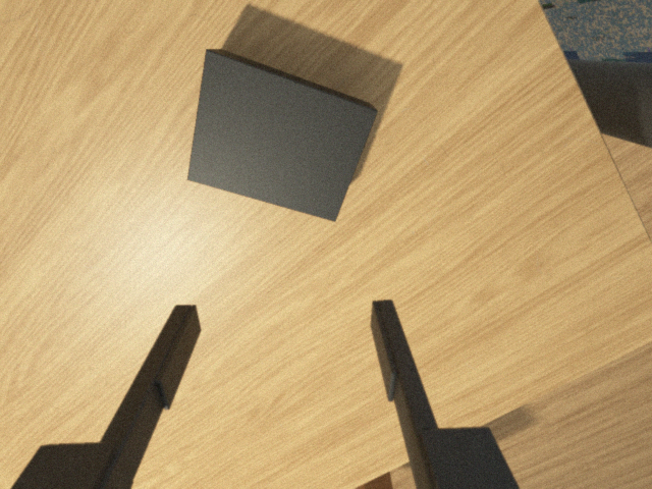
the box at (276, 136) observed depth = 0.252 meters
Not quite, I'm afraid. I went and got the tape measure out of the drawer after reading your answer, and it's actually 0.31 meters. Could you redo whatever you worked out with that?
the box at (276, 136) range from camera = 0.31 meters
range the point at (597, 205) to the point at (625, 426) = 3.048 meters
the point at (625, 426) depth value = 2.467 meters
